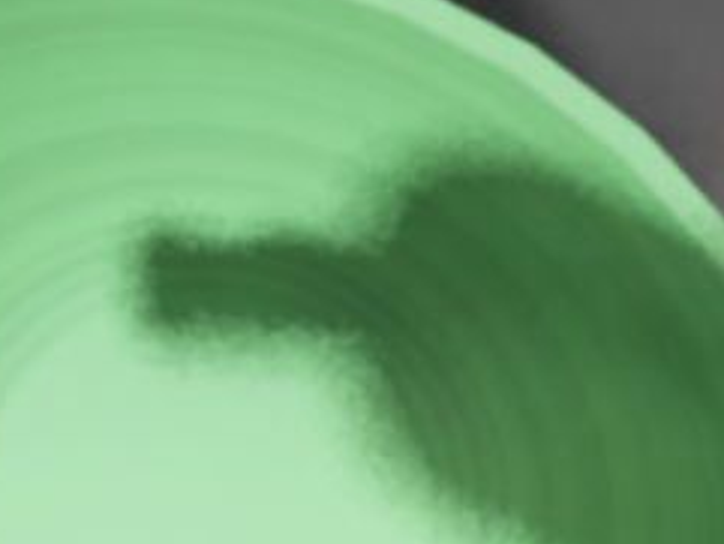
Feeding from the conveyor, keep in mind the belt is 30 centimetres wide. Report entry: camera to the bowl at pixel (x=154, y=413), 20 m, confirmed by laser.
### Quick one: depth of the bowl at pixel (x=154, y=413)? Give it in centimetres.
20 m can't be right. It looks like about 20.1 centimetres.

